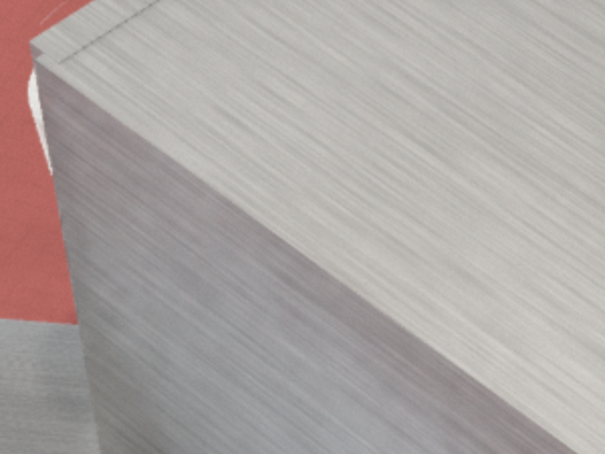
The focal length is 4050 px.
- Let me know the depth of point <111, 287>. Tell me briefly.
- Depth: 1.227 m.
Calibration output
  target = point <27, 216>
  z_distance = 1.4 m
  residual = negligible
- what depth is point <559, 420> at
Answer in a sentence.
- It's 1.049 m away.
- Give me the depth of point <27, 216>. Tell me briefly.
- 1.4 m from the camera.
